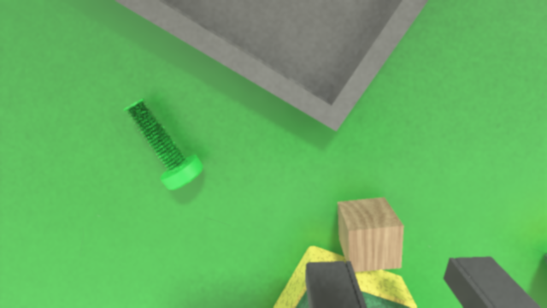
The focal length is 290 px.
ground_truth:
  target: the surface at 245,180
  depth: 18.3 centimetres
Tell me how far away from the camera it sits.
Depth: 18.3 centimetres.

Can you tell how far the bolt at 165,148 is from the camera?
The depth is 15.8 centimetres.

